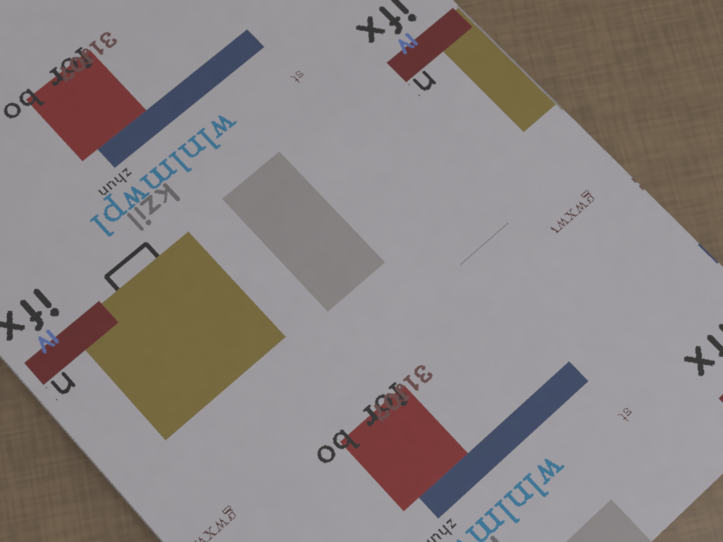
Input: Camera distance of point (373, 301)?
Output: The camera is 48.3 cm from point (373, 301).
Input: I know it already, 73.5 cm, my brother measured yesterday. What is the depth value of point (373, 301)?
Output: Based on your figure, 73.5 cm.
